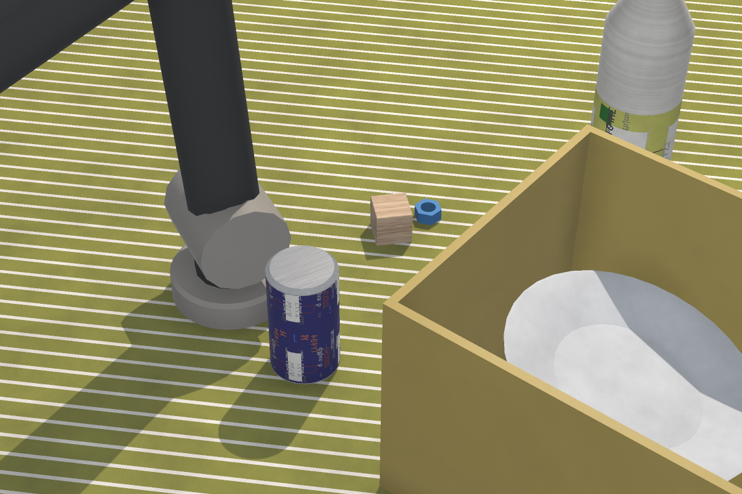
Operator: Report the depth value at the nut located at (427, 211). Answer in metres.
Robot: approx. 1.491 m
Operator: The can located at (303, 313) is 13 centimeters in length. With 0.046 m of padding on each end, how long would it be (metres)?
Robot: 0.222 m
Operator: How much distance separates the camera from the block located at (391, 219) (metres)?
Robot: approx. 1.4 m
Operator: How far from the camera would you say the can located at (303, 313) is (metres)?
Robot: approx. 1.208 m
